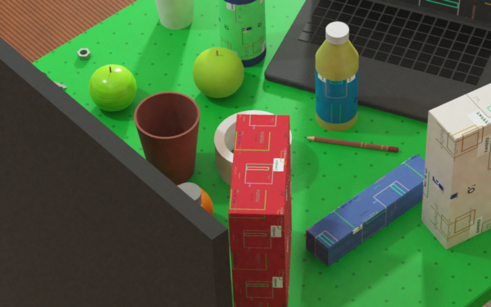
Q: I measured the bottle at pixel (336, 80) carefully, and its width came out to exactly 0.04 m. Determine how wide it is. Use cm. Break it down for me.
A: Real size ~ 4.0 cm (given)
No estimate is needed, so the answer is 4.0 cm.
